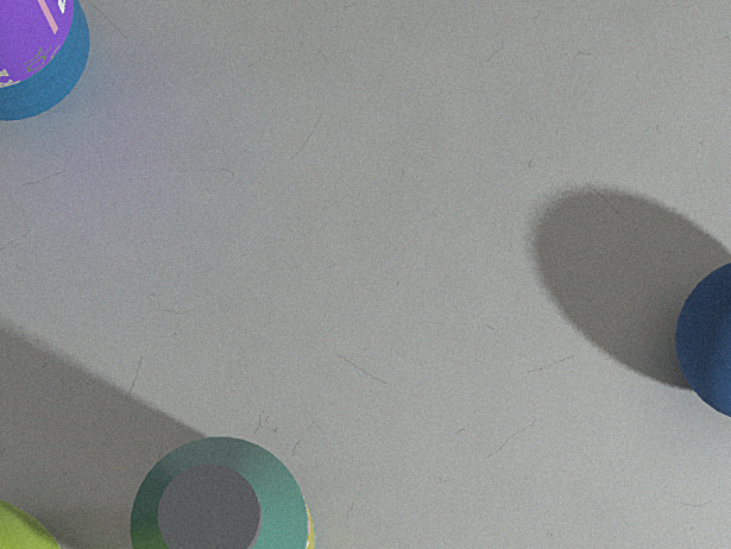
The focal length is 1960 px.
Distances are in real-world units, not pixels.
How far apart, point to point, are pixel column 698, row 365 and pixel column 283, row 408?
Roughly 14.8 centimeters.

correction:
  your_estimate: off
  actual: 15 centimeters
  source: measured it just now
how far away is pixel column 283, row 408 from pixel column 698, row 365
15 centimeters.

